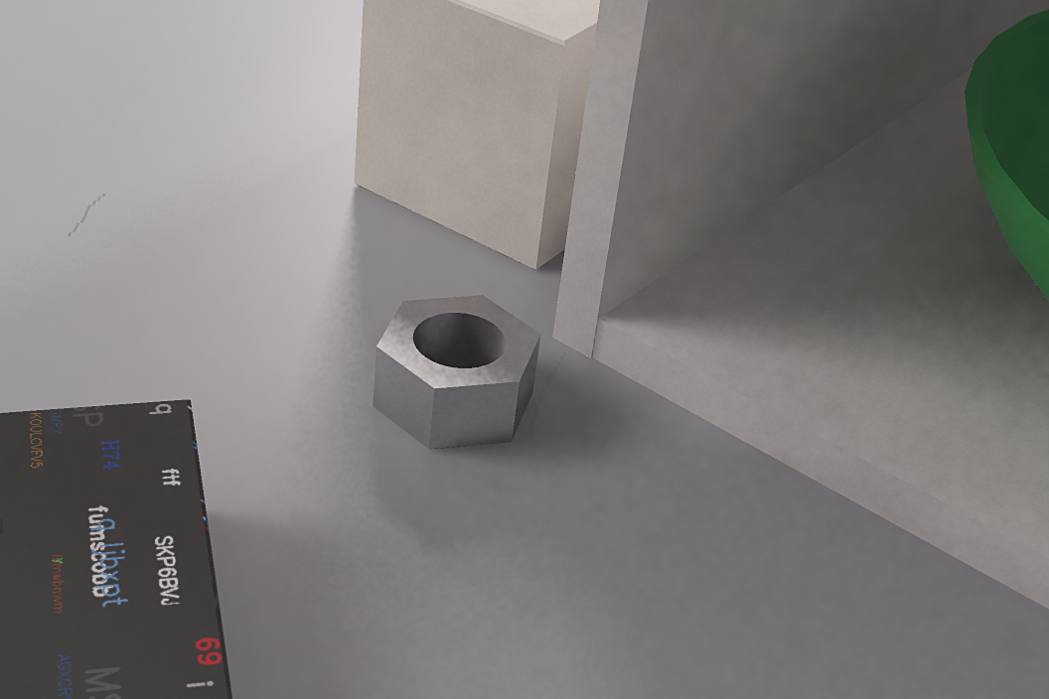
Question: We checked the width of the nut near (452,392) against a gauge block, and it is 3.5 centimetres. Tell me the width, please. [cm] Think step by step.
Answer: Real span ≈ 3.5 cm, as given
So the width is 3.5 cm.
